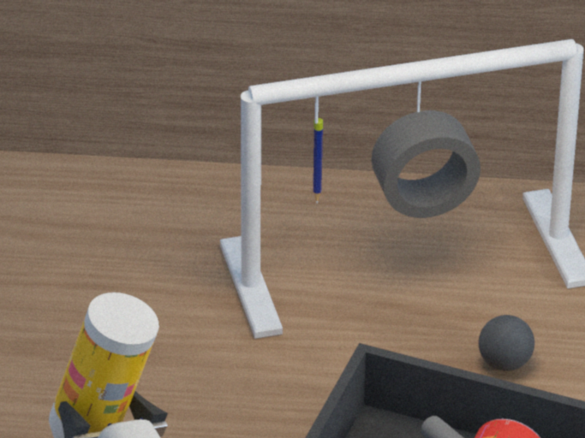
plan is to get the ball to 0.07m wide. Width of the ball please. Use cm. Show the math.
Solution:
Distance from the camera ~ 327.0 cm
Edges: (479, 343), (534, 343)
Size in pixels = 534 - 479 = 55 px
Focal length ~ 3160 px
Real size = distance from the camera * size in pixels / focal length = 327.0 * 55 / 3160 = 5.7 cm
